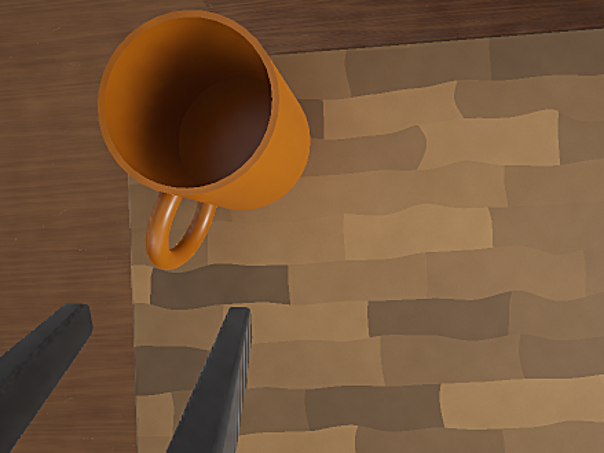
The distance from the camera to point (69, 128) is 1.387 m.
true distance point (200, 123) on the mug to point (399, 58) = 0.158 m.
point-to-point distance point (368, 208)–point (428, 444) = 0.177 m.
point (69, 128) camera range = 1.387 m.
